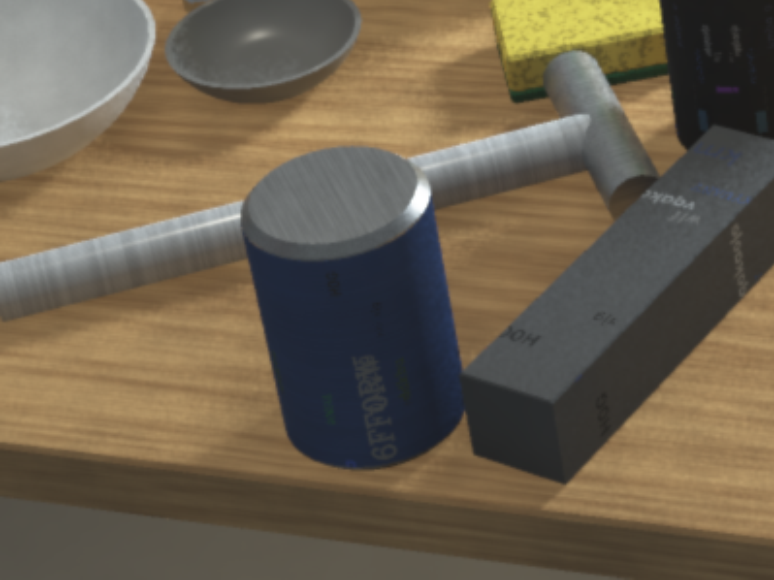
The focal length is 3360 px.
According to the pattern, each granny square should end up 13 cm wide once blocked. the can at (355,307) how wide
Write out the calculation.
Distance from the camera ≈ 130.3 cm
Endpoints: (263, 326), (447, 290)
Span in the image = √((447 - 263)² + (326 - 290)²) = 187 px
Actual span = distance from the camera · span in the image / focal length = 130.3 · 187 / 3360 = 7.3 cm
